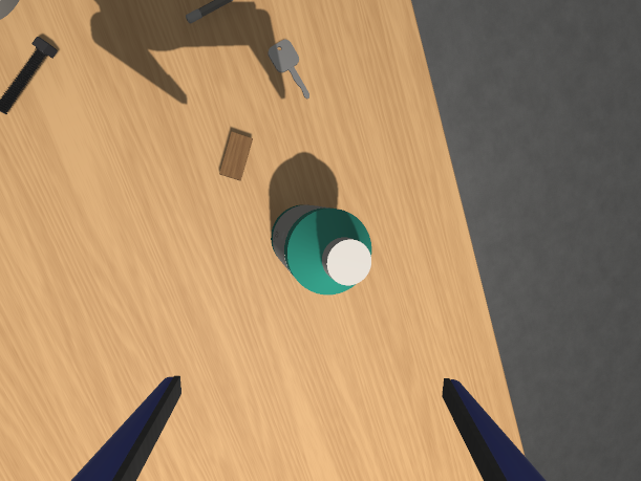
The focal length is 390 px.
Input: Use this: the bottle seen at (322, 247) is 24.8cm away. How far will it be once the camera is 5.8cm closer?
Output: 19cm.
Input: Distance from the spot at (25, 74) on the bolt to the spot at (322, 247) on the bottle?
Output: Around 26.6cm.
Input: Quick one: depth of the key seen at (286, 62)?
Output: Around 34.6cm.
